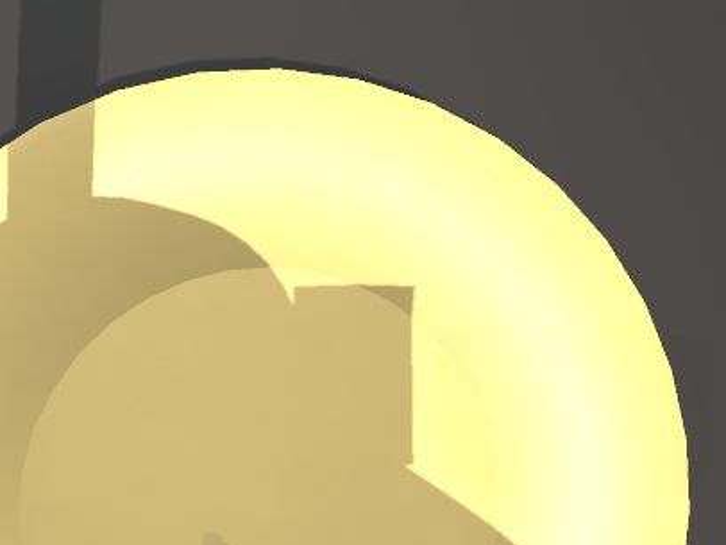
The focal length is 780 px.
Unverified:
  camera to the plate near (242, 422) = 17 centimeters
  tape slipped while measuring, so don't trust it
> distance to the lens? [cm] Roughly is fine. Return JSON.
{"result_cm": 19}
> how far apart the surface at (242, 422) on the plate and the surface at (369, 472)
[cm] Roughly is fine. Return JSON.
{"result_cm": 3}
